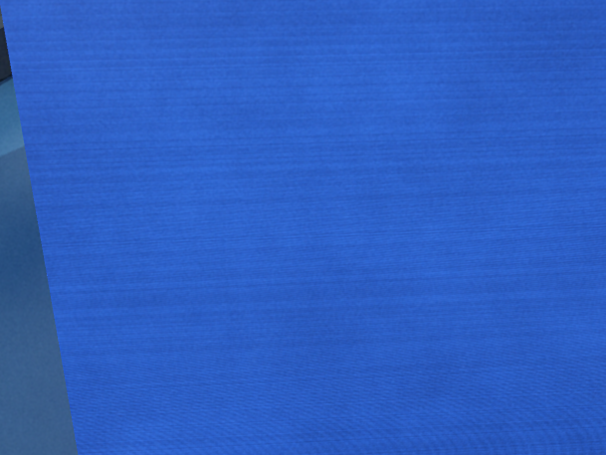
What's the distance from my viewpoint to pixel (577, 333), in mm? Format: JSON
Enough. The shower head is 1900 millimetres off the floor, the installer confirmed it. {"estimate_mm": 257}
